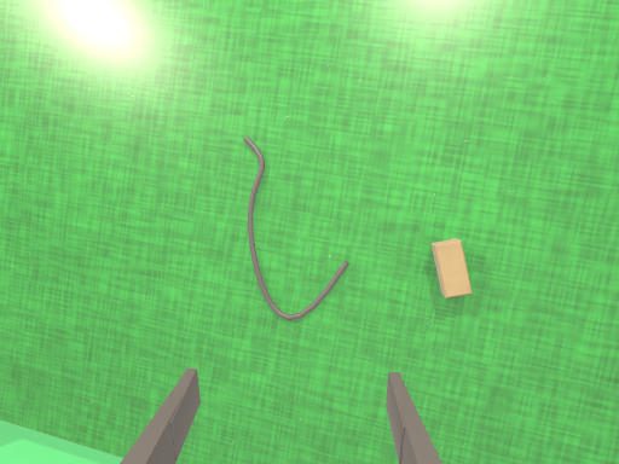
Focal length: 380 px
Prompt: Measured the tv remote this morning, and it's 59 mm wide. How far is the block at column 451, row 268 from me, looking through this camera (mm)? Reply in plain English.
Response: Looks like 316 mm.

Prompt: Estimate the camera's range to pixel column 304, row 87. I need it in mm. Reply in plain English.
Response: 354 mm, roughly.

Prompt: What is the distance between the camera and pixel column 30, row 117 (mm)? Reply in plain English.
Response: It's 408 mm away.

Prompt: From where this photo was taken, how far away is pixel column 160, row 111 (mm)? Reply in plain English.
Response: Estimated at 381 mm.

